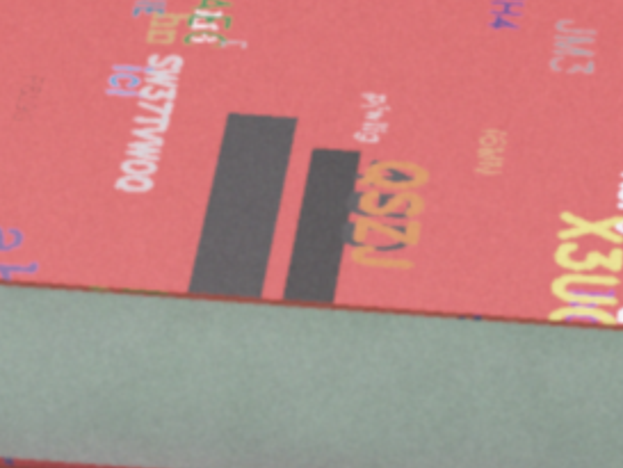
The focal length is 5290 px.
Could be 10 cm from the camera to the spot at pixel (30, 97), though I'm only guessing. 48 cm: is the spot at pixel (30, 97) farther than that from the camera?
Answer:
yes
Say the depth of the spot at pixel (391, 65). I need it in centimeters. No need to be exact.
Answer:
Maybe 68 cm.
